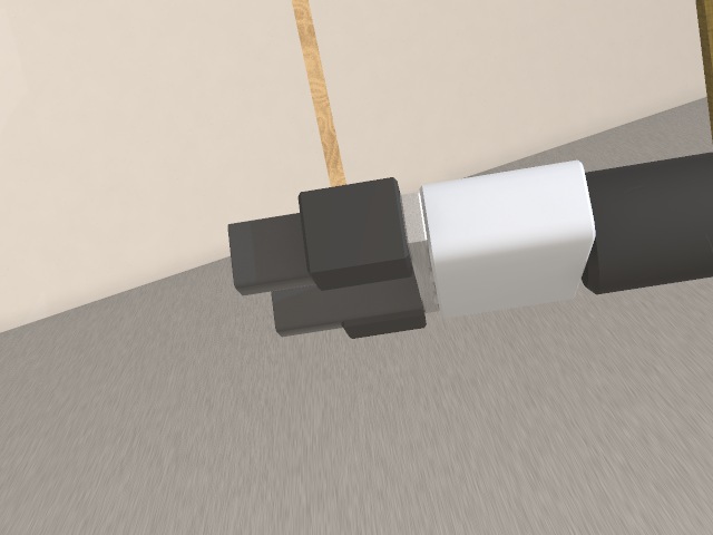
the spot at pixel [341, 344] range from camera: 248 cm.
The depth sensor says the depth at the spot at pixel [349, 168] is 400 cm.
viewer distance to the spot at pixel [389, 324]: 46 cm.
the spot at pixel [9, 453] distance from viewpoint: 246 cm.
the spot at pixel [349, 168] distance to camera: 400 cm.
